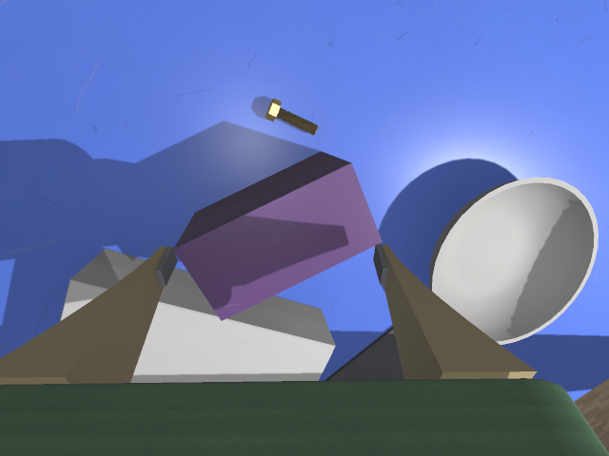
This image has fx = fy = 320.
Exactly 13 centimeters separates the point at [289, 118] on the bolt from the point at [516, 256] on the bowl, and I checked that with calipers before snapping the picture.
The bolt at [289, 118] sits 12 centimeters from the camera.
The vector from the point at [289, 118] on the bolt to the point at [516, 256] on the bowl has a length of 13 centimeters.
